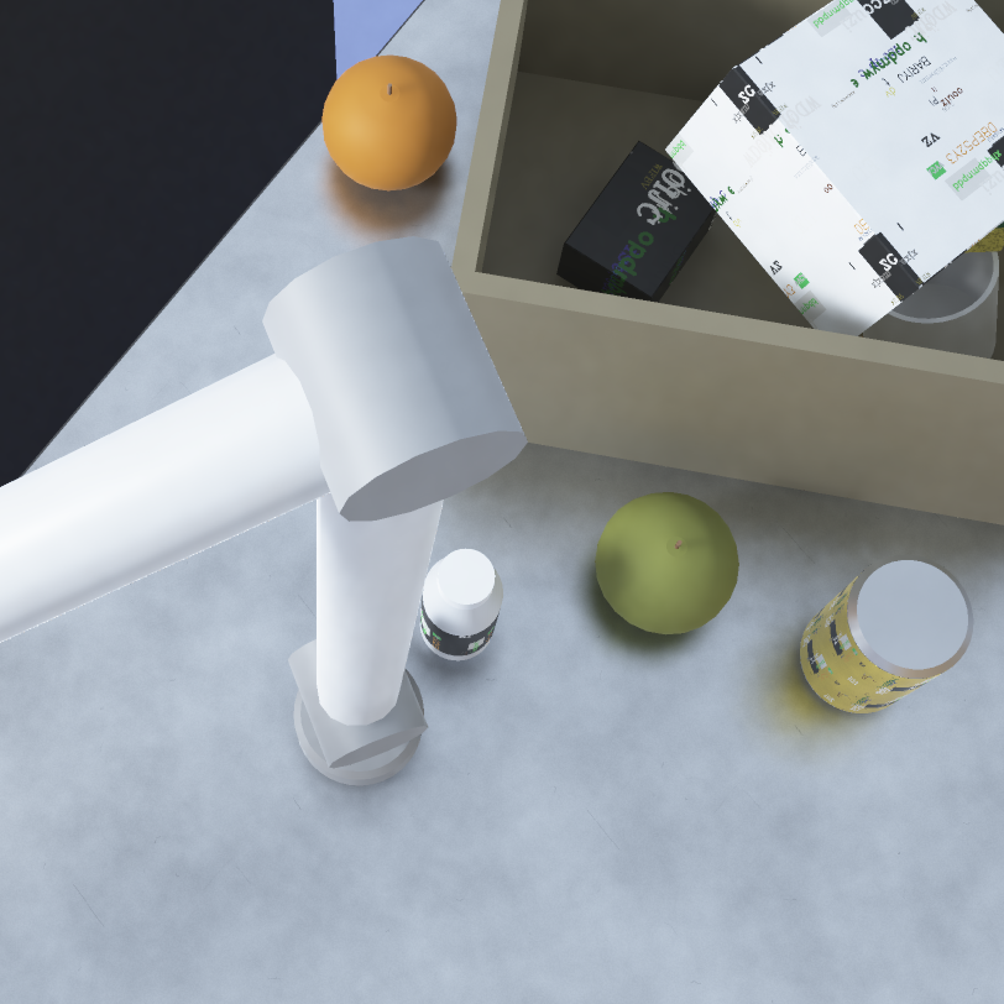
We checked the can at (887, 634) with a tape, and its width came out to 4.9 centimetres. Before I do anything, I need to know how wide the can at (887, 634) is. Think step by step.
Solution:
Real size: about 4.9 cm (your figure)
There's nothing to calculate: the width is 4.9 cm.
